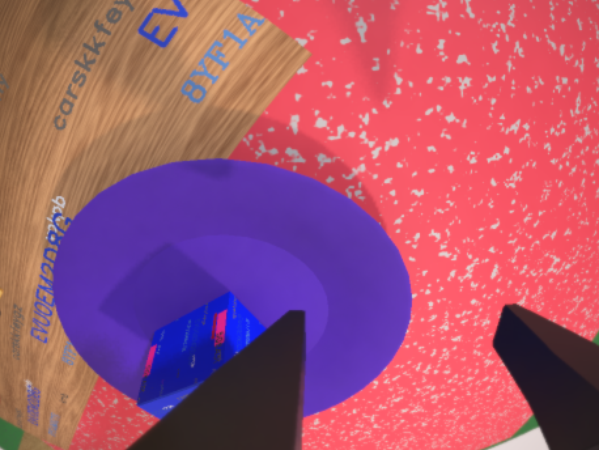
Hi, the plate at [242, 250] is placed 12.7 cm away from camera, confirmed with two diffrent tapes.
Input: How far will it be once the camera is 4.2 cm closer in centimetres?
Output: 8.5
